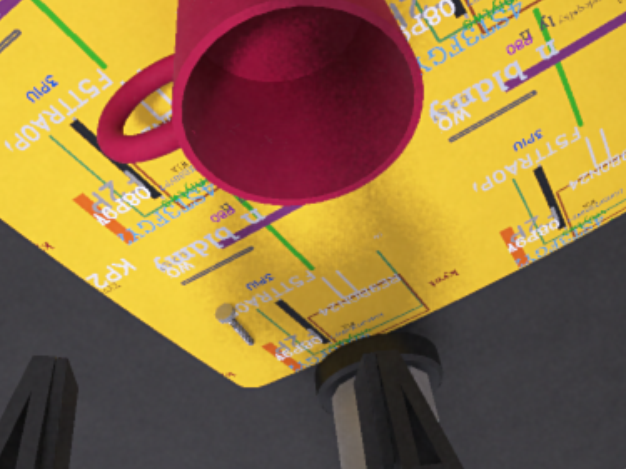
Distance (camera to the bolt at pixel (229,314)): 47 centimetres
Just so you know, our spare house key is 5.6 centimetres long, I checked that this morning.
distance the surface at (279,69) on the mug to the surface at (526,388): 48.5 centimetres
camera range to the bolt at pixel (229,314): 47 centimetres
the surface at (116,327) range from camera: 48.8 centimetres
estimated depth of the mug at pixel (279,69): 33.3 centimetres
